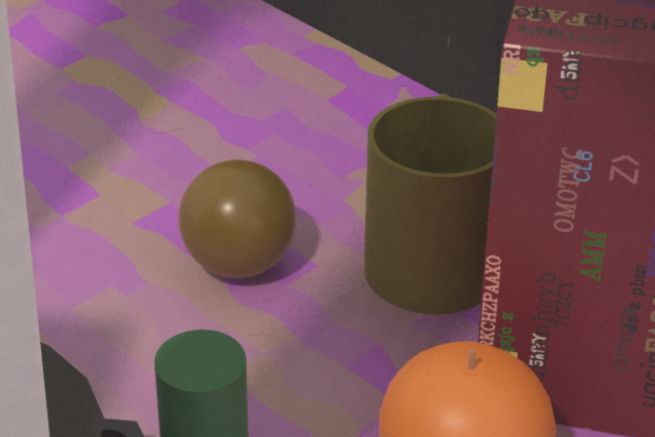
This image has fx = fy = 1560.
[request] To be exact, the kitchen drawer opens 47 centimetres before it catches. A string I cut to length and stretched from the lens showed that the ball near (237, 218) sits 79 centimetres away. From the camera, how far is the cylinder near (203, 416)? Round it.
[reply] Roughly 67 centimetres.
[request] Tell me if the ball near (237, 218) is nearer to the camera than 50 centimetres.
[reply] No.
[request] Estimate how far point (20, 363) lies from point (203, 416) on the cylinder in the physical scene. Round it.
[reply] Roughly 21 centimetres.
